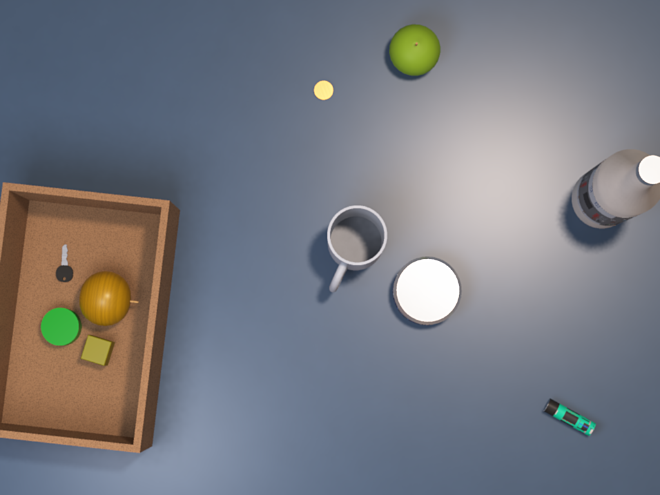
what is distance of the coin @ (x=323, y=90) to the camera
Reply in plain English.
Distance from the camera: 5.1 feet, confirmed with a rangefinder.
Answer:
No need to estimate: it's 5.1 feet.
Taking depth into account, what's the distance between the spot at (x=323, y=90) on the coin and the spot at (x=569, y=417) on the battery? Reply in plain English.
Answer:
It comes to 1.4 feet.
